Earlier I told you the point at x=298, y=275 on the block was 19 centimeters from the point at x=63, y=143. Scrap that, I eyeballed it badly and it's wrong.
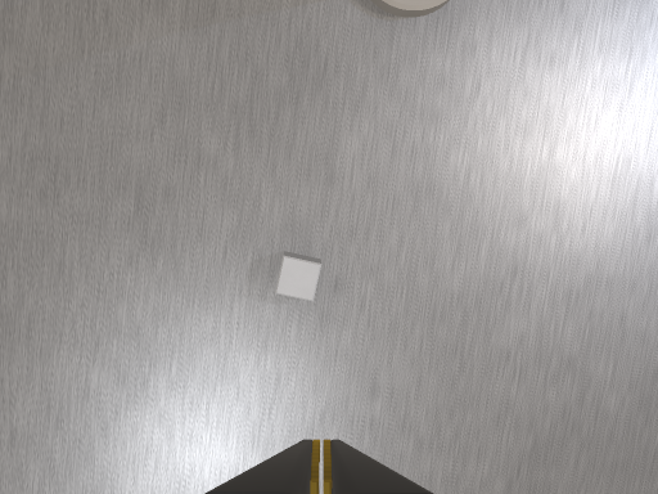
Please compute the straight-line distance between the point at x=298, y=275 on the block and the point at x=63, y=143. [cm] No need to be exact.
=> 22
